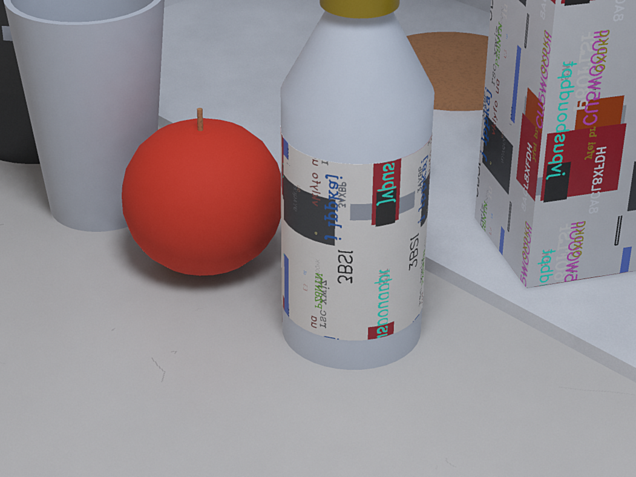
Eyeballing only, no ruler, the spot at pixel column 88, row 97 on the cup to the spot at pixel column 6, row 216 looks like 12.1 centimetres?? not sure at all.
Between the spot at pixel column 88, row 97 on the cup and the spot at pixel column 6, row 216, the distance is 9.2 centimetres.
